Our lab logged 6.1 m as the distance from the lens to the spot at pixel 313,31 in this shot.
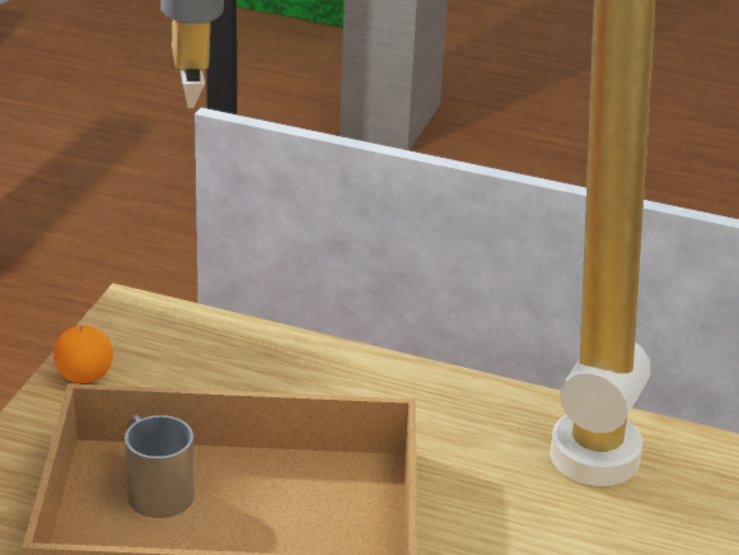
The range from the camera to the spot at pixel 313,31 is 6.1 m.
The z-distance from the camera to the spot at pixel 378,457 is 2.35 m.
